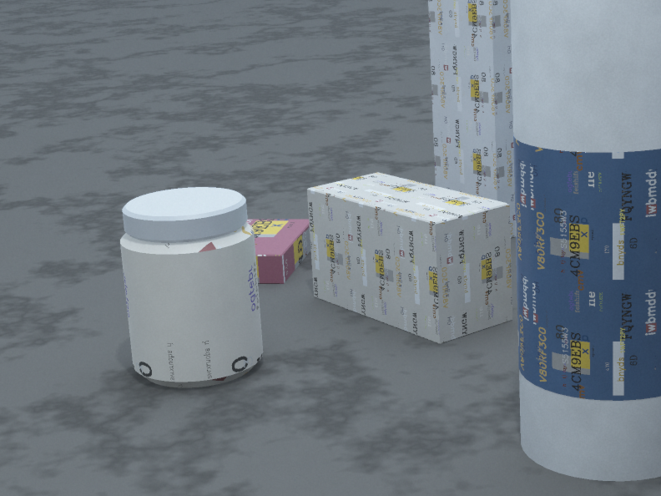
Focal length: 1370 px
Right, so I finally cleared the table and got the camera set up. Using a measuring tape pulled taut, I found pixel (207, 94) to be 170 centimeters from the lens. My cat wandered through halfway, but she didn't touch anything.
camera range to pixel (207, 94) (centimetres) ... 170
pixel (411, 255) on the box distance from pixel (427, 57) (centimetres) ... 113
